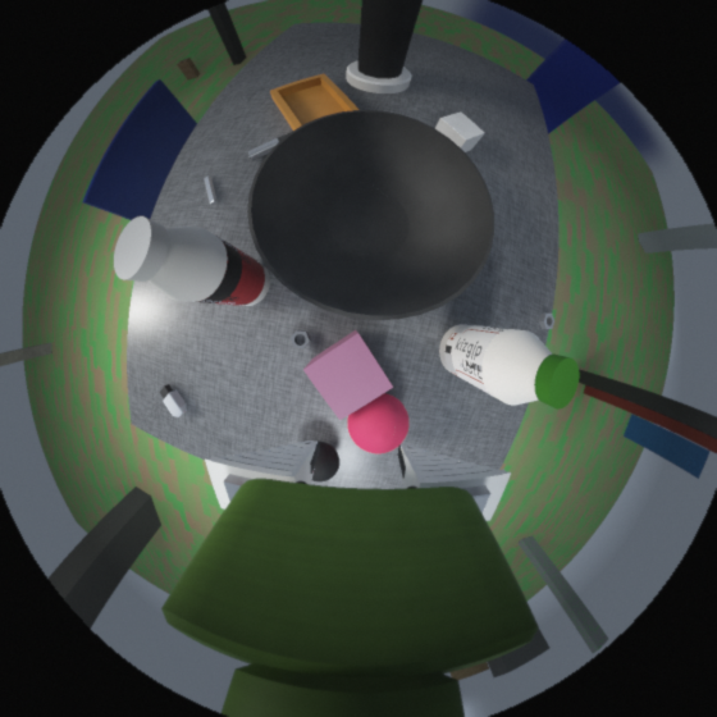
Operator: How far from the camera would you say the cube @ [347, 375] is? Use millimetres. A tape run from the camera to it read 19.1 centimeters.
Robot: 191 mm.
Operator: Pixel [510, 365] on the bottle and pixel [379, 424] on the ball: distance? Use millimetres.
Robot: 114 mm.
